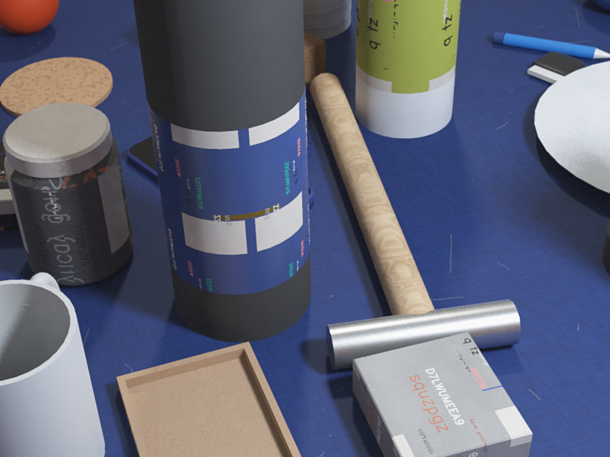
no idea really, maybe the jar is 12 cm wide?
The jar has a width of 7 cm.
